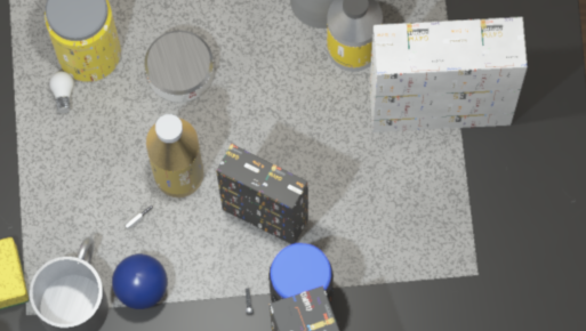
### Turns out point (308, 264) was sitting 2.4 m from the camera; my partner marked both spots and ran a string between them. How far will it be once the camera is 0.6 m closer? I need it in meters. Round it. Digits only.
1.8

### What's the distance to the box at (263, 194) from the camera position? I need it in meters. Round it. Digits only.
2.4

